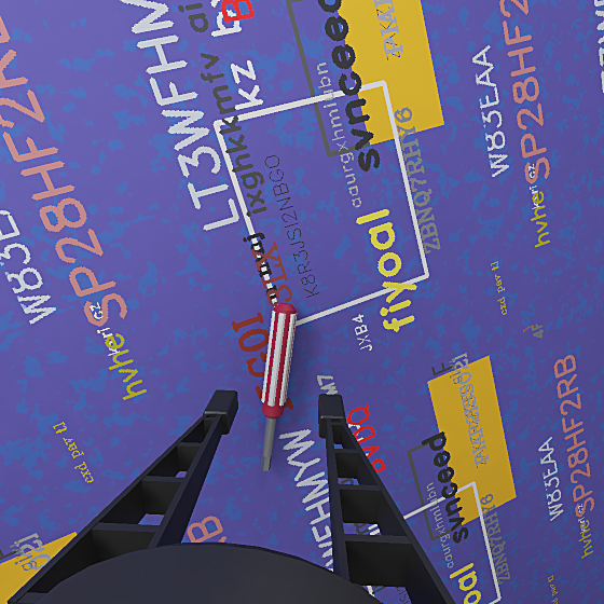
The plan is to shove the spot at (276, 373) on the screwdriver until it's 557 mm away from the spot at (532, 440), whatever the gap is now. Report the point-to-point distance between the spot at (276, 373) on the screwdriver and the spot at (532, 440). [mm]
229 mm.
